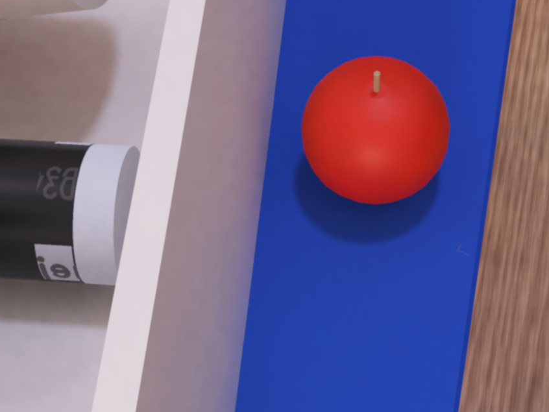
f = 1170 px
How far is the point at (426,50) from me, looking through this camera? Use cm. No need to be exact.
about 53 cm
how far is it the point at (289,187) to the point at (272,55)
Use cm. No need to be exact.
about 6 cm
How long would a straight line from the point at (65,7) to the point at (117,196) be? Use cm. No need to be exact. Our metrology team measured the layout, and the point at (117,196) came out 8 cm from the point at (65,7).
8 cm
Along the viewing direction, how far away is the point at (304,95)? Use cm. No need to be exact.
about 53 cm
